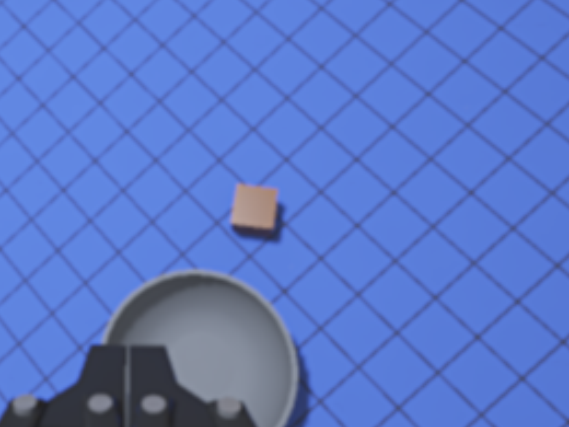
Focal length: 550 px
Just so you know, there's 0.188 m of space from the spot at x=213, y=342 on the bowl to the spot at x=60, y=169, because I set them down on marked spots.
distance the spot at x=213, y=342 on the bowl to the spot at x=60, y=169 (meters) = 0.188
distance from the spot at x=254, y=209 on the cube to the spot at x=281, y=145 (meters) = 0.068
